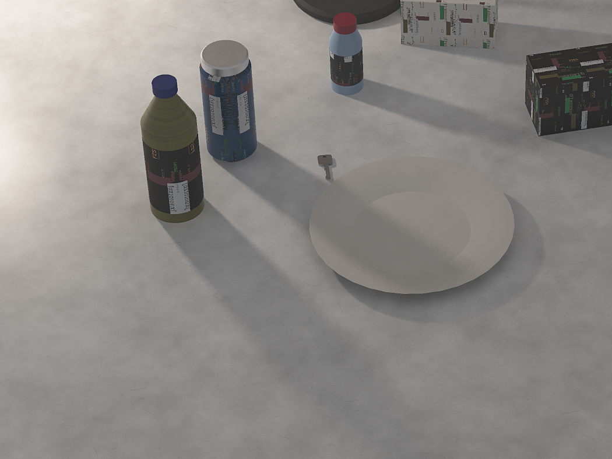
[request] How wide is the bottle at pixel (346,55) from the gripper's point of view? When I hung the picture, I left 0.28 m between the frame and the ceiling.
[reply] Approximately 0.04 m.
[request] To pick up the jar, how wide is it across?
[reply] Approximately 0.06 m.
